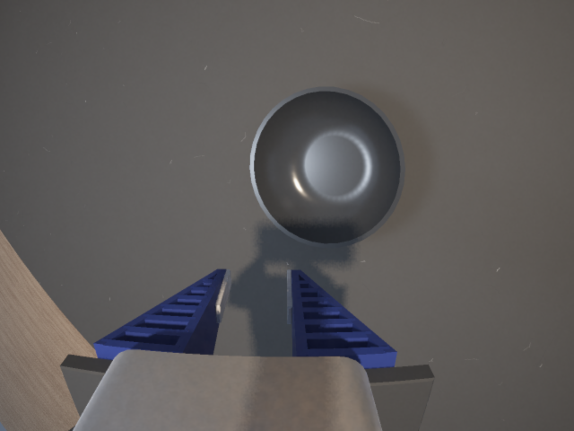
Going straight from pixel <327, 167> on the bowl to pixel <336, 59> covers 7.8 centimetres.
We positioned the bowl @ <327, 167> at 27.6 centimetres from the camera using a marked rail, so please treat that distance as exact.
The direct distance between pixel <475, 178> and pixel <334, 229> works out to 10.7 centimetres.
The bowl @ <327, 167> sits 27.6 centimetres from the camera.
